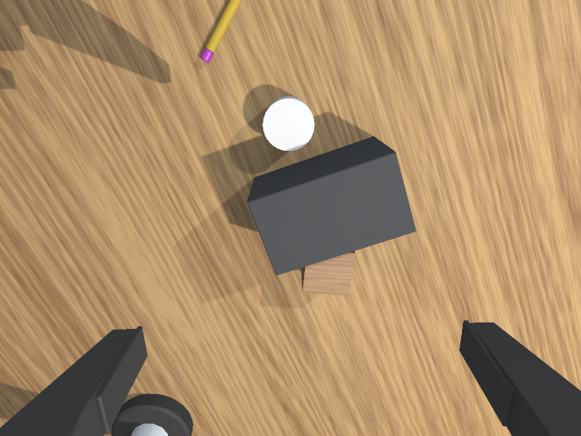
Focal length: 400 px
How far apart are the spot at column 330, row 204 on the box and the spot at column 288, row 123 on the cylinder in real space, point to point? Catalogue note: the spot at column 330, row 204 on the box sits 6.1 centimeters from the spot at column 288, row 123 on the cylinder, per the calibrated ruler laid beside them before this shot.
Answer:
6.1 centimeters
